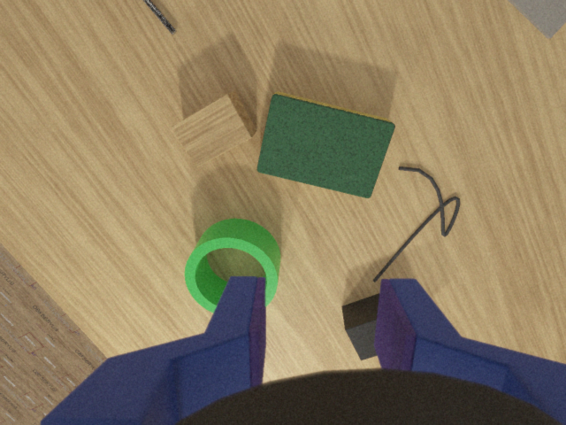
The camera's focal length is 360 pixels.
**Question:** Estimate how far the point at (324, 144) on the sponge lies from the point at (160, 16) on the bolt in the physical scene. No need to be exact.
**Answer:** 19 centimeters

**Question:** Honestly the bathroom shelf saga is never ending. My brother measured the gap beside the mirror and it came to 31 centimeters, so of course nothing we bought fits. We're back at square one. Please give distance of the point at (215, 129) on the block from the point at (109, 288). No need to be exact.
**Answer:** 26 centimeters

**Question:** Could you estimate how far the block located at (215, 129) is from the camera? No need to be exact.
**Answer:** 33 centimeters

